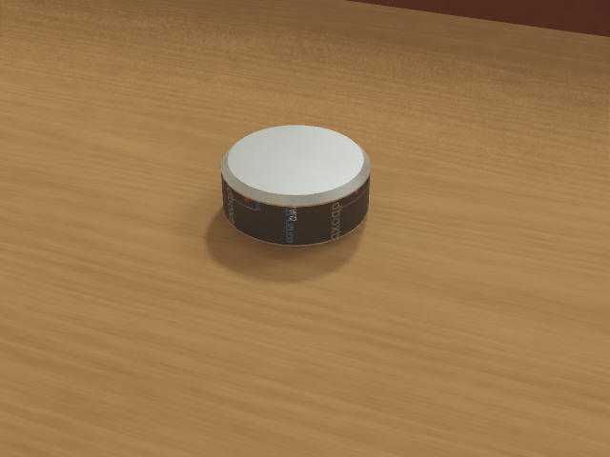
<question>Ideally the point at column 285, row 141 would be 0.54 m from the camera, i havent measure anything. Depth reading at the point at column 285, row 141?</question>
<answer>0.522 m</answer>
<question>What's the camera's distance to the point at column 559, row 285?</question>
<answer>0.469 m</answer>
